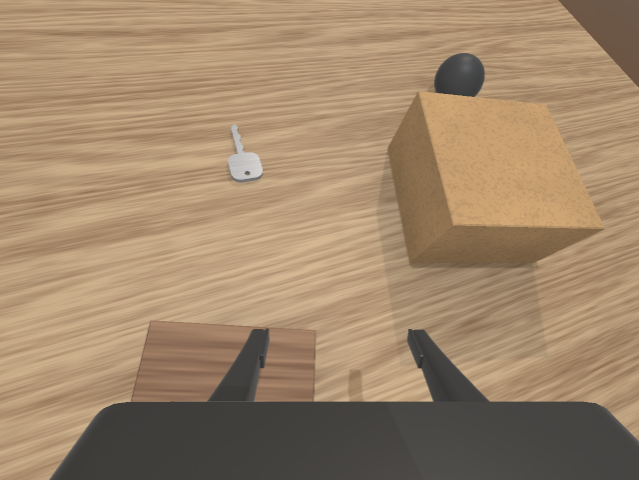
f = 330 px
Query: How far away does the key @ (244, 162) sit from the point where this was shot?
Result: 24.5 cm
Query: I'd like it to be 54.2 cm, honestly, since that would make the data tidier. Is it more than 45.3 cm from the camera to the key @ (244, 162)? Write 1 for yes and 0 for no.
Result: 0
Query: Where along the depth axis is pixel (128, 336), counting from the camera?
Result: 18.6 cm
